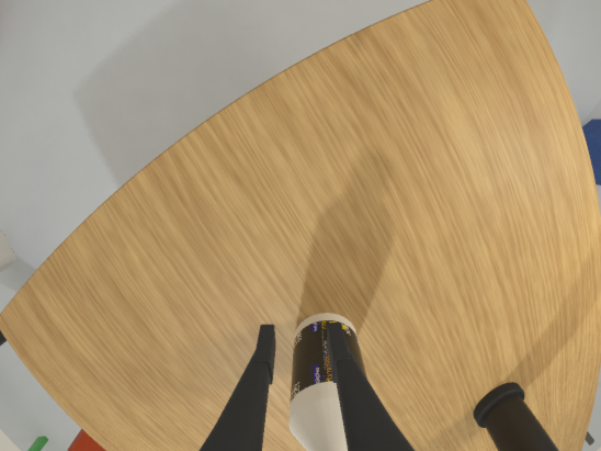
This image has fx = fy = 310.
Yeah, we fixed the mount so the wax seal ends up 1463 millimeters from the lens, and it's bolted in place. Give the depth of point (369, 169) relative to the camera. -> That's 276 millimeters.
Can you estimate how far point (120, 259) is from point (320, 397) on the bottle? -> 260 millimeters or so.
